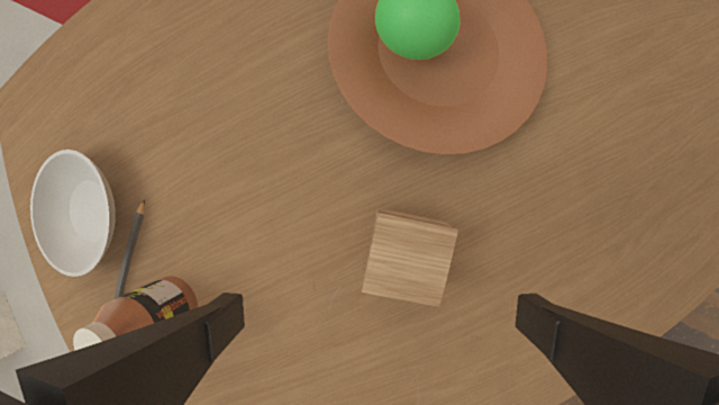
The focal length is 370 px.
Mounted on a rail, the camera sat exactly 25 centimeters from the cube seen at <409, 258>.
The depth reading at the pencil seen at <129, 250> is 30.7 centimeters.
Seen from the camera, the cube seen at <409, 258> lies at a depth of 25 centimeters.
